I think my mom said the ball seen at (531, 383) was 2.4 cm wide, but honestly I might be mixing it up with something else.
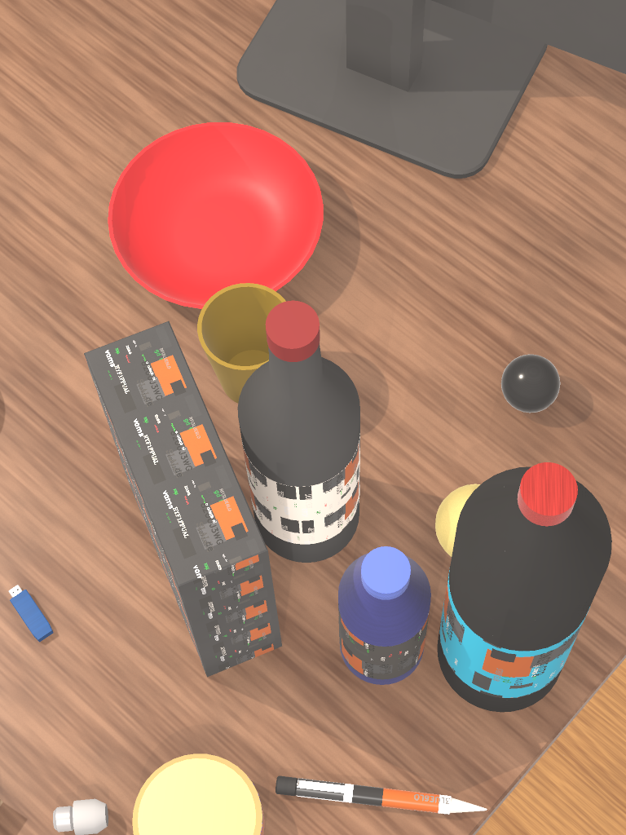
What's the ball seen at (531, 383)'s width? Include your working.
Depth ≈ 118.7 cm
Opposite edges: (501, 383), (559, 383)
Size in pixels = 559 - 501 = 58 px
Focal length ≈ 1640 px
Actual size = depth · size in pixels / focal length = 118.7 · 58 / 1640 = 4.2 cm
